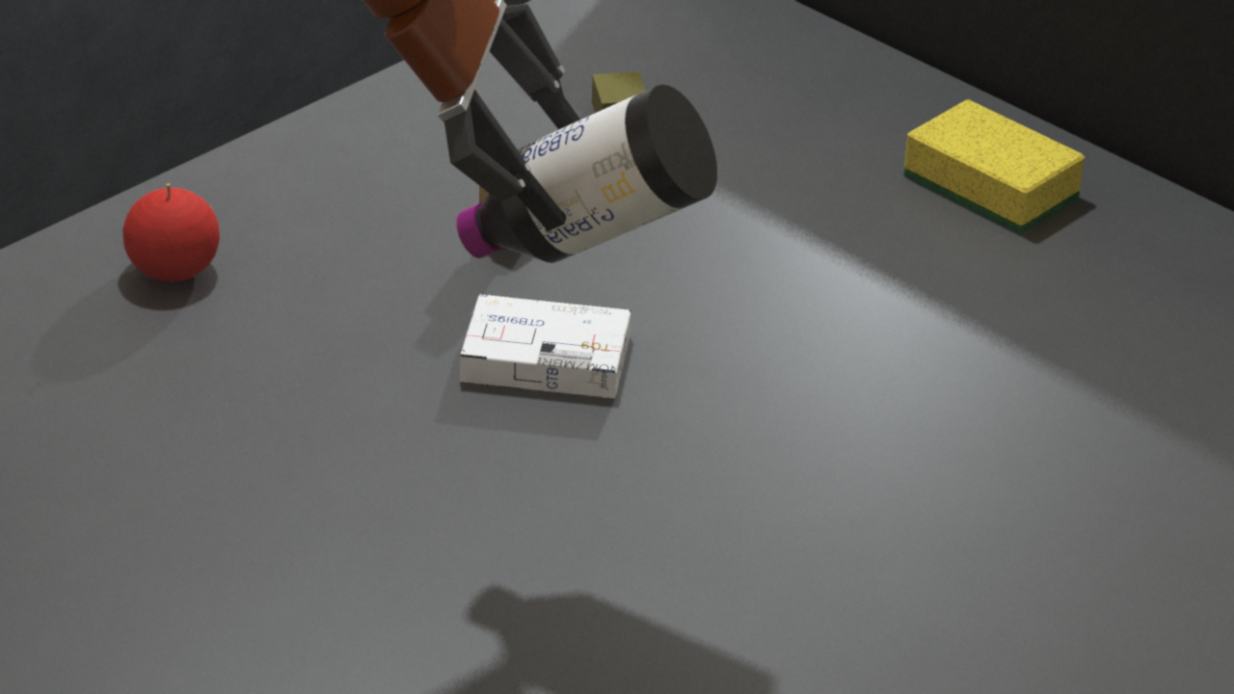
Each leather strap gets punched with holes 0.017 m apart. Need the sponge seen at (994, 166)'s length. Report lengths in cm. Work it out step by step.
Depth ≈ 224.0 cm
Edges: (916, 129), (1070, 203)
Size in the image = sqrt((1070 - 916)^2 + (203 - 129)^2) = 171 px
Focal length ≈ 3160 px
Real size = depth * size in the image / focal length = 224.0 * 171 / 3160 = 12.1 cm
